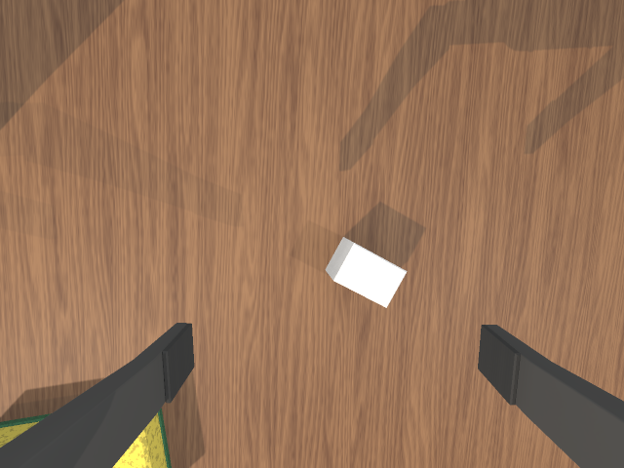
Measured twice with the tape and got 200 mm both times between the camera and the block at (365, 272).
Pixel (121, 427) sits 82 mm from the camera.
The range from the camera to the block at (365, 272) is 200 mm.
